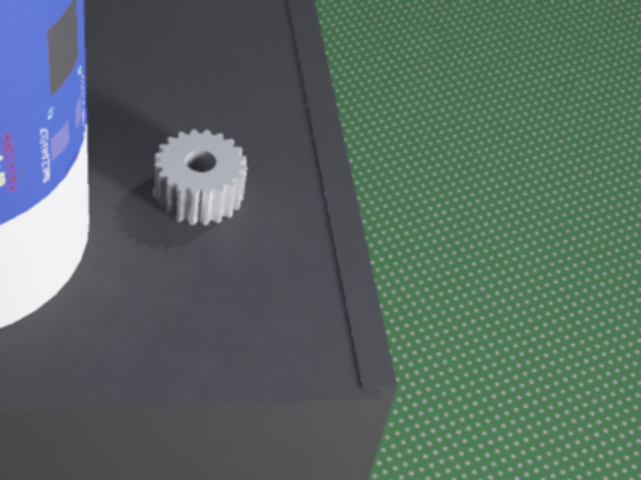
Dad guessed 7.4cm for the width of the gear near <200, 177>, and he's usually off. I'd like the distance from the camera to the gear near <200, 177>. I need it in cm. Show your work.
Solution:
Actual size ~ 2.7 cm
Edge pixels: (155, 177), (245, 177)
Apparent size = 245 - 155 = 90 px
Focal length ~ 1240 px
Depth = focal length * actual size / apparent size = 1240 * 2.7 / 90 = 37.2 cm
